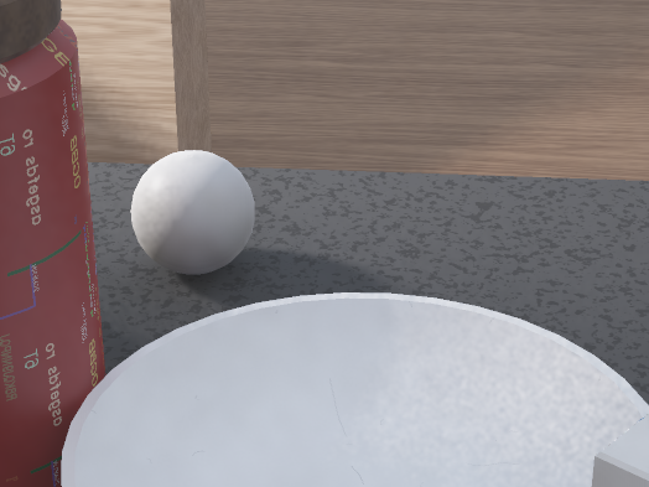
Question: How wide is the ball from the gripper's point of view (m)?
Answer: 0.037

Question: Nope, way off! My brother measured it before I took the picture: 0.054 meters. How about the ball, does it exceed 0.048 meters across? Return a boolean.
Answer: True

